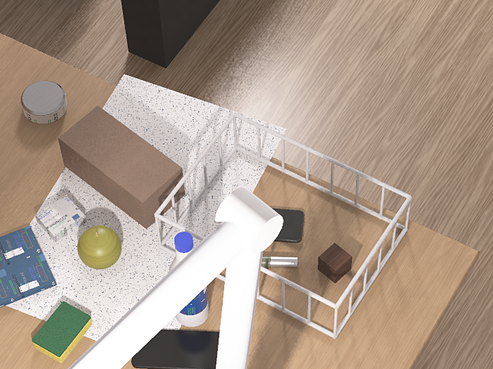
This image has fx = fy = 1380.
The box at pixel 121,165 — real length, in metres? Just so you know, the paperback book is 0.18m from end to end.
0.22
